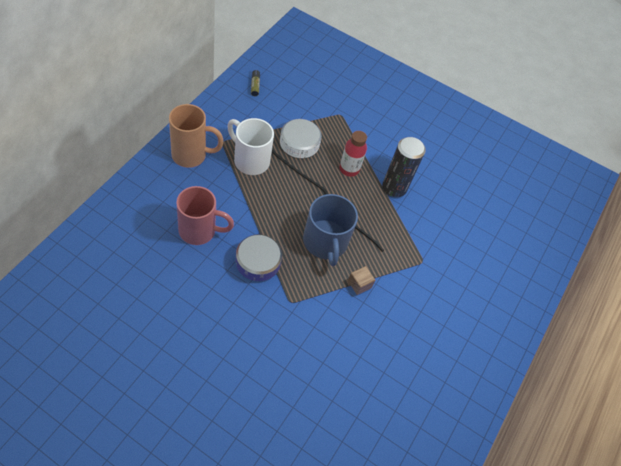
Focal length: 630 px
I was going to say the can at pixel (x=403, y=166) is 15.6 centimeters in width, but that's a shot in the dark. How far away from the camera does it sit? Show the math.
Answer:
Actual size: about 5.1 cm
Edge pixels: (391, 161), (415, 172)
Size in the image = sqrt((415 - 391)^2 + (172 - 161)^2) = 26 px
Depth = focal length * actual size / size in the image = 630 * 5.1 / 26 = 123.6 cm
